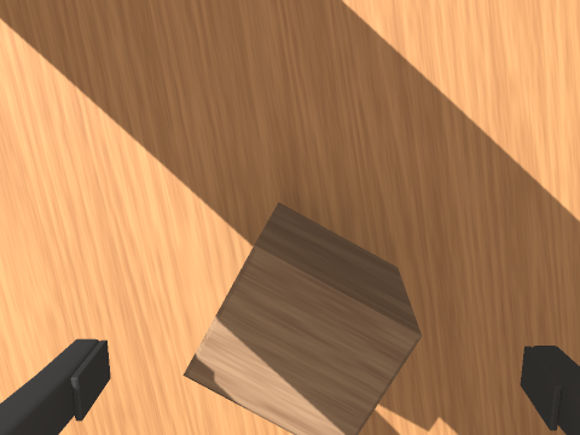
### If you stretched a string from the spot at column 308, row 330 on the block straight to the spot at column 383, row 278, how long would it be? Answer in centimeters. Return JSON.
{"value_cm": 4.4}

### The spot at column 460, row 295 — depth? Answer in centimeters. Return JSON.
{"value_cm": 21.2}

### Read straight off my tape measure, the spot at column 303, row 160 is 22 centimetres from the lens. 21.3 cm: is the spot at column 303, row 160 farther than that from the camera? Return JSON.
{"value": true}

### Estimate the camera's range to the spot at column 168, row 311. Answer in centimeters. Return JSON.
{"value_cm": 23.8}

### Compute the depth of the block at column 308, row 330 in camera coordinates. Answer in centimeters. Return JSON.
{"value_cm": 16.1}

